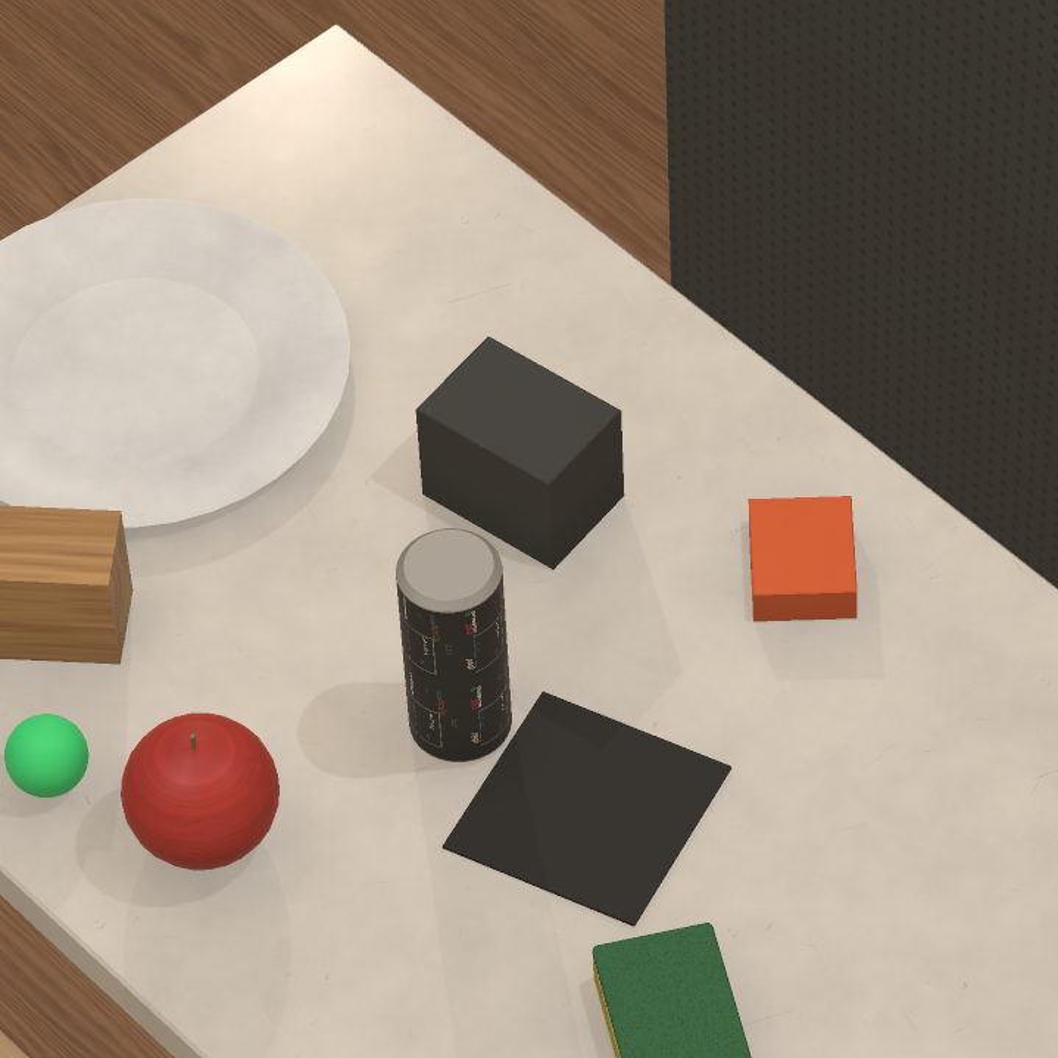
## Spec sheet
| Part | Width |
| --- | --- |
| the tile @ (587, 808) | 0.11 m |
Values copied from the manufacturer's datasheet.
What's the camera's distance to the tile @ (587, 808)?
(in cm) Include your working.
Physical span = 11.0 cm (your figure)
Edges: (493, 769), (684, 847)
Span in pixels = √((684 - 493)² + (847 - 769)²) = 206 px
Focal length ≈ 5460 px
Depth = focal length × physical span / span in pixels = 5460 × 11.0 / 206 = 291.6 cm
